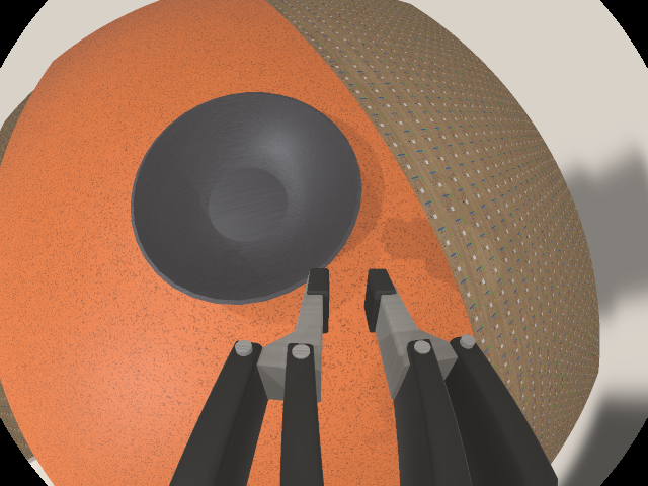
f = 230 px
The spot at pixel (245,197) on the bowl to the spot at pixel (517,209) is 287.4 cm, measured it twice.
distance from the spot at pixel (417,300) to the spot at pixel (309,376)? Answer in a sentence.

It comes to 25.4 cm.

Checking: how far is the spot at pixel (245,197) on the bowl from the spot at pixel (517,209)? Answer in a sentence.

I get 287.4 cm.

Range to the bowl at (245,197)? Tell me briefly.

Depth: 26 cm.

